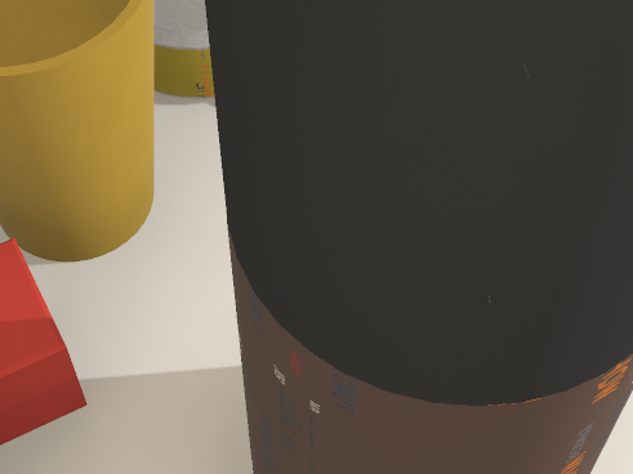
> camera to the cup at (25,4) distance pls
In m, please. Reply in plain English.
Looks like 0.382 m.
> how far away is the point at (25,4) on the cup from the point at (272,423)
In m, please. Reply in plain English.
About 0.179 m.
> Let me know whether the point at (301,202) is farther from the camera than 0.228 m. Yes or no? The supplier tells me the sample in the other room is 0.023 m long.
No.
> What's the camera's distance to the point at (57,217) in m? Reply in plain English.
Depth: 0.377 m.
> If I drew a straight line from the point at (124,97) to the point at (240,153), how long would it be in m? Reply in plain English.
roughly 0.161 m
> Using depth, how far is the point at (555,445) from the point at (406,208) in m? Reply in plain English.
Estimated: 0.089 m.
